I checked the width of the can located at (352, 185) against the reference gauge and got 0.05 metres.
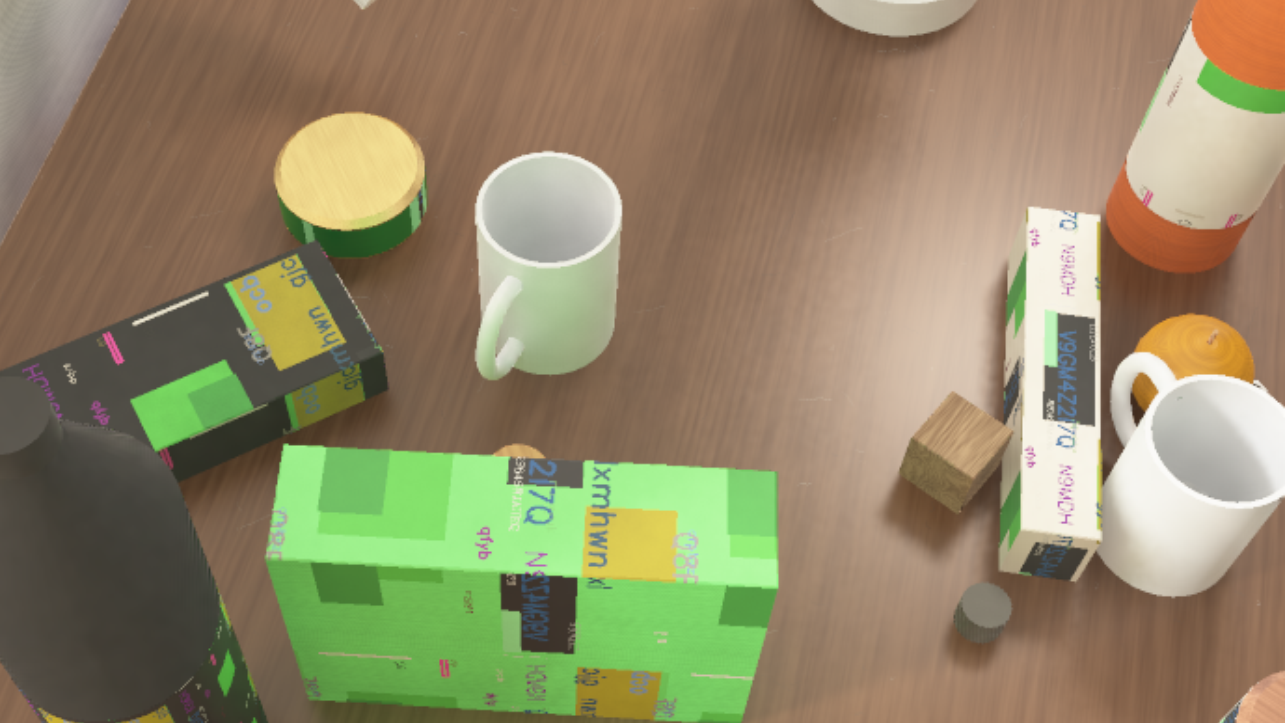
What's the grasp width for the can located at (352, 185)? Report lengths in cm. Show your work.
Actual span: about 5.0 cm (your figure)
So the width is 5.0 cm.
